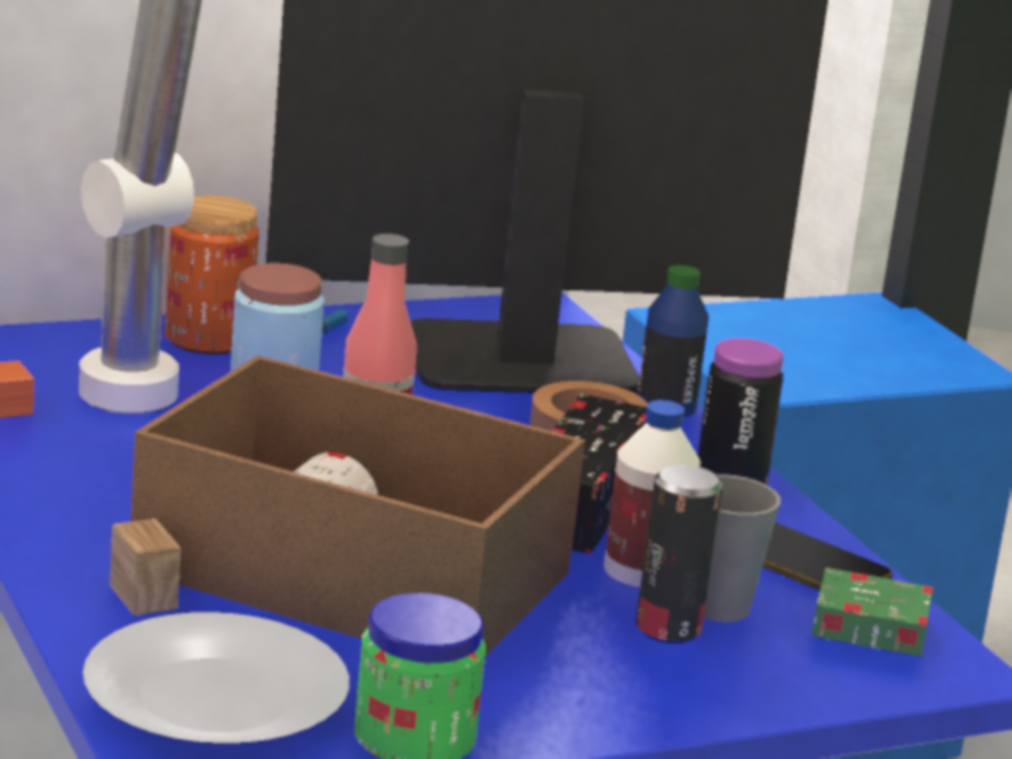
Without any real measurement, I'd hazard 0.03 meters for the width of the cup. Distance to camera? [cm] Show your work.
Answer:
True size ≈ 4.4 cm
Endpoints: (713, 547), (765, 552)
Apparent size = sqrt((765 - 713)^2 + (552 - 547)^2) = 52 px
Focal length ≈ 2560 px
Distance = focal length * true size / apparent size = 2560 * 4.4 / 52 = 216.6 cm
